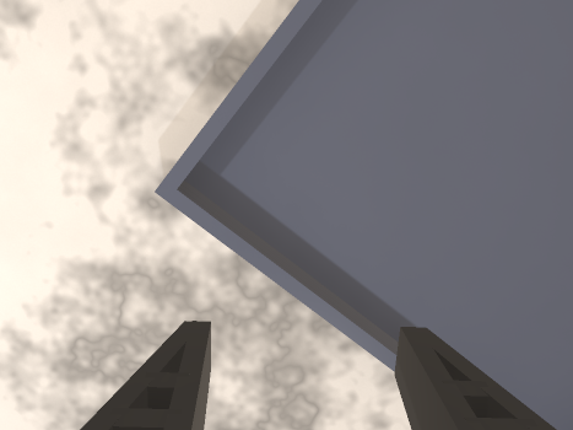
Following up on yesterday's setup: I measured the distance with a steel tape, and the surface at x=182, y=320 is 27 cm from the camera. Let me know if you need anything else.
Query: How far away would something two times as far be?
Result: It works out to 54 cm.
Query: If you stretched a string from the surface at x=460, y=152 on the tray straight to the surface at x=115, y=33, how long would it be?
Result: Straight line: 15.5 cm.
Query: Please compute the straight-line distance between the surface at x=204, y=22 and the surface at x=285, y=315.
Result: Straight line: 13.9 cm.
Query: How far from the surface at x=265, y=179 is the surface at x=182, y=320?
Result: 8.2 cm
